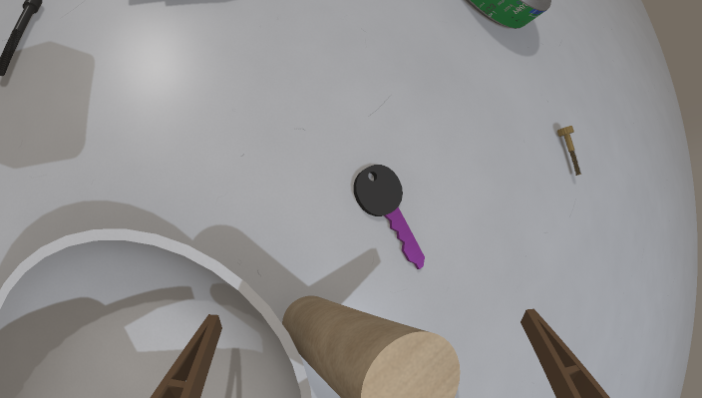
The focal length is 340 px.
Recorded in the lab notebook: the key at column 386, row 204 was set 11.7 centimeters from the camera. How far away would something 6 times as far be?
70.2 centimeters
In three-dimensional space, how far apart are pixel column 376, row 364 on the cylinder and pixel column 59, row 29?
approximately 14.9 centimeters
